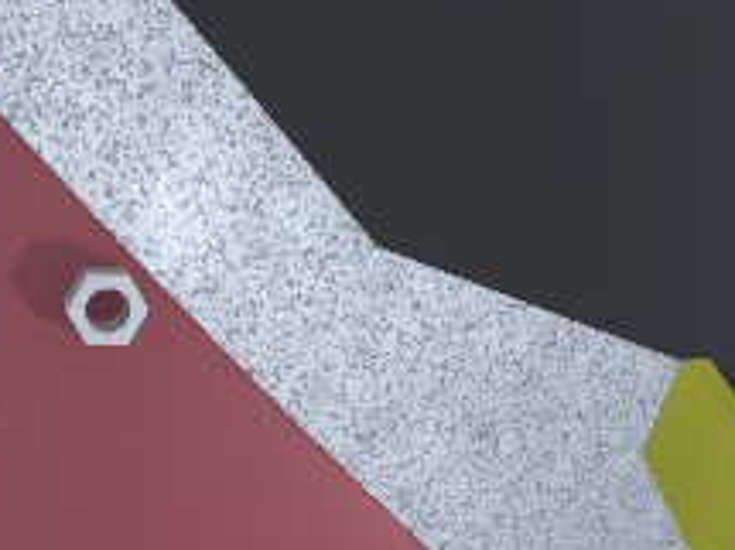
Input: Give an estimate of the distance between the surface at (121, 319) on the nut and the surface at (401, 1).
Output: They're about 41 cm apart.
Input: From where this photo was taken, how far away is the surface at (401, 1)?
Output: It's 59 cm away.
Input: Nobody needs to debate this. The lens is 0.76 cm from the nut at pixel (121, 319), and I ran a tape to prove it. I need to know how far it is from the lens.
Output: I think there's been a mix-up: it looks like 27.3 cm, not 0.76 cm.
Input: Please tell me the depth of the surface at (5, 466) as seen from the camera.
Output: Close to 27 cm.
